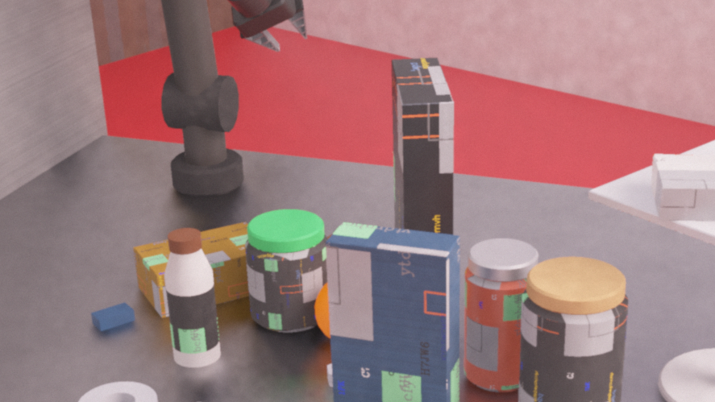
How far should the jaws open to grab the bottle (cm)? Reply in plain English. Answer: It measures about 4.4 cm.
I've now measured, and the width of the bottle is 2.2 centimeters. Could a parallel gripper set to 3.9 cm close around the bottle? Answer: Yes
